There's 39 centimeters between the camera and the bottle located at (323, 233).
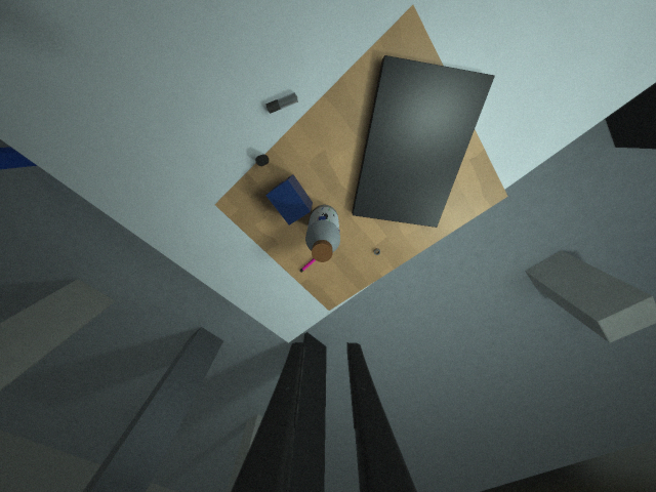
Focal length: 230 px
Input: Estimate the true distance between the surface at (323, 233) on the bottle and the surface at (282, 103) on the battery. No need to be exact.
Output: about 25 centimeters
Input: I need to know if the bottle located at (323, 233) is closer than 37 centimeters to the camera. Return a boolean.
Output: false
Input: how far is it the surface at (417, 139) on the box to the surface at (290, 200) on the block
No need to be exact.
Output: about 27 centimeters
